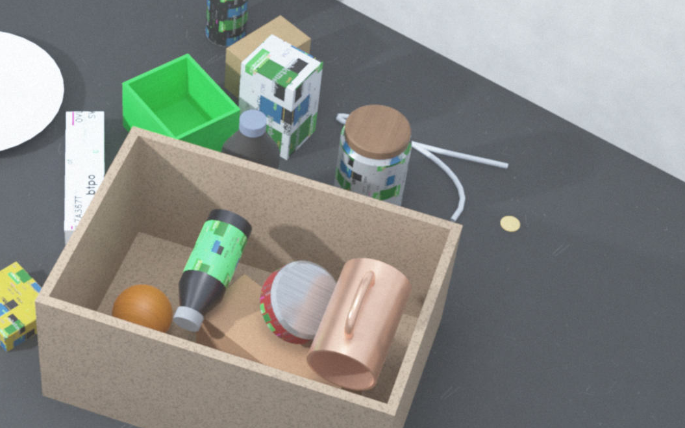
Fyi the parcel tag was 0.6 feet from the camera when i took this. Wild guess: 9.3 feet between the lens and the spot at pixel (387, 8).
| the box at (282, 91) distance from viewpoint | 6.4 feet |
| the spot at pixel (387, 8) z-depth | 7.2 feet |
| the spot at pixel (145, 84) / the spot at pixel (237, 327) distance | 1.3 feet |
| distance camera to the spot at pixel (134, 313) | 5.9 feet |
